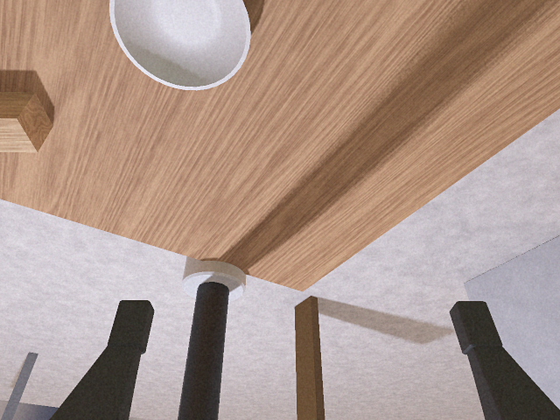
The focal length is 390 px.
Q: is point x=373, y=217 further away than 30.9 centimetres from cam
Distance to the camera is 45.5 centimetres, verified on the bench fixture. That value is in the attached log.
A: yes
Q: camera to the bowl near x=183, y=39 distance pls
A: Depth: 28.7 centimetres.
